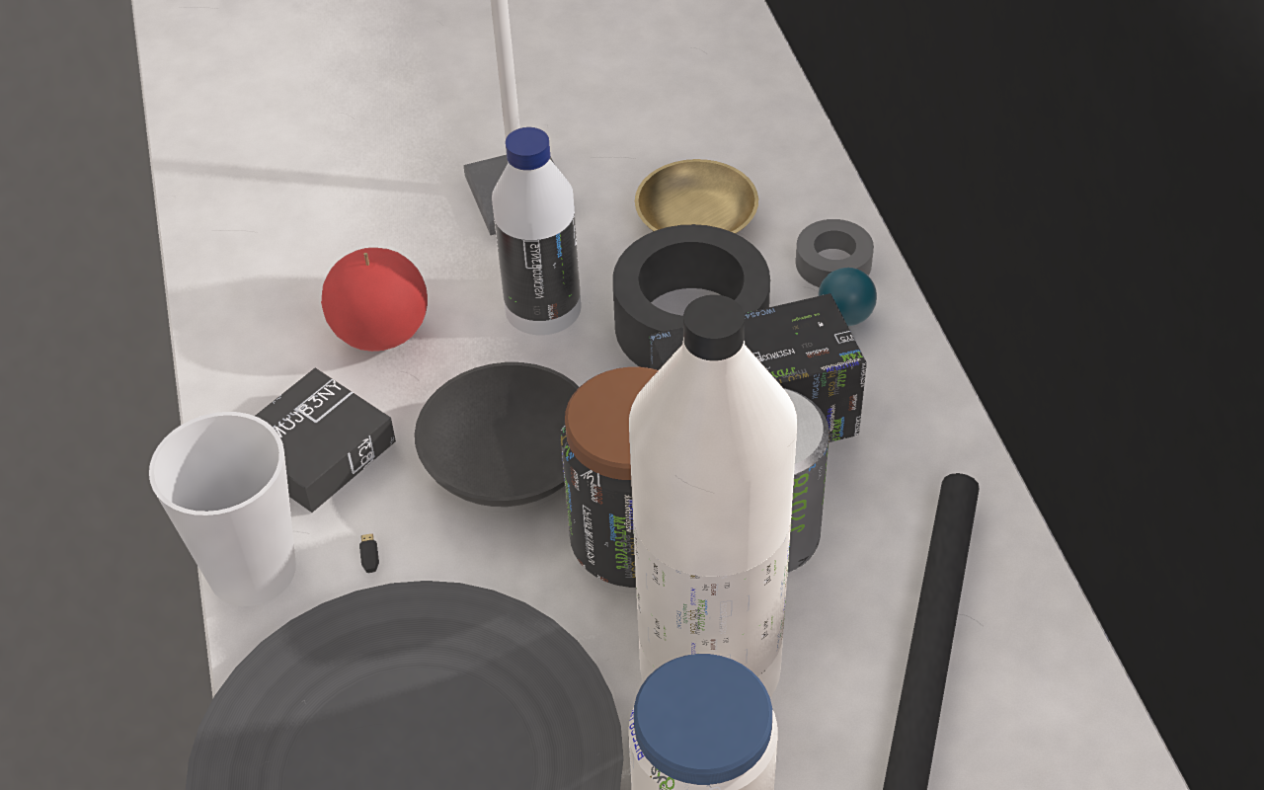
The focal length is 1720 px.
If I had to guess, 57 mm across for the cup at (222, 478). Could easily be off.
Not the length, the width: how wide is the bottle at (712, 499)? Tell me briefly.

Around 84 mm, I'd say.

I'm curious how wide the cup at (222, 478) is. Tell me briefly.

roughly 75 mm

